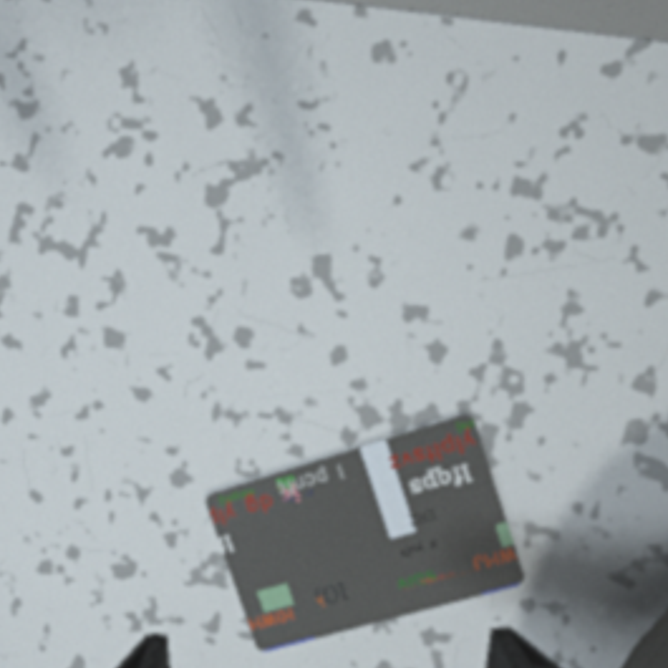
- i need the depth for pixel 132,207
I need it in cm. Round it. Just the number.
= 17
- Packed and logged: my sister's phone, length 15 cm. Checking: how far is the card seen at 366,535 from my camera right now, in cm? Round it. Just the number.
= 17
